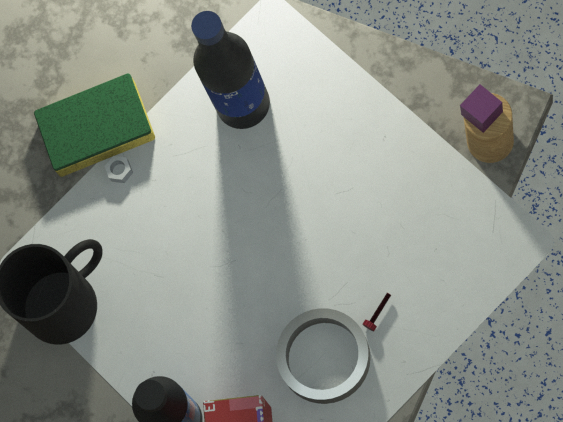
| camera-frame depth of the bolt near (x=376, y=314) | 196 centimeters. |
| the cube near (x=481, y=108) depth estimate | 190 centimeters. |
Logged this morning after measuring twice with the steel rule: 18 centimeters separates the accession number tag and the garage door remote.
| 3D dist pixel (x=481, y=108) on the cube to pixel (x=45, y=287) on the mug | 51 centimeters. |
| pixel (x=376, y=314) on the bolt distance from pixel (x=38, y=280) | 37 centimeters. |
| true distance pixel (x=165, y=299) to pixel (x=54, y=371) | 14 centimeters. |
